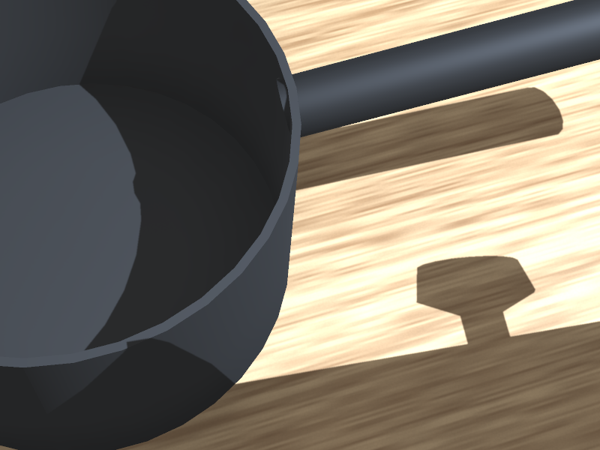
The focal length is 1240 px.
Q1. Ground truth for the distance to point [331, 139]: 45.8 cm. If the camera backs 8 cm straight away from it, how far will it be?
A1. 53.8 cm

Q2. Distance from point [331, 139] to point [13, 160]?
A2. 11.6 cm

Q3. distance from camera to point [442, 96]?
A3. 37 cm

